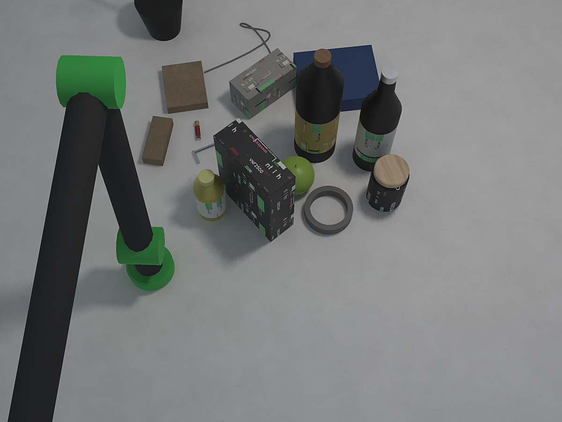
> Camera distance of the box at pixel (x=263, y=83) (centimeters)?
152.9 centimeters
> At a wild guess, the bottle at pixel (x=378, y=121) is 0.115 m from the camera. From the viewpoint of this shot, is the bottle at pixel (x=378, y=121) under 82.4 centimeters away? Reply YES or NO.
NO
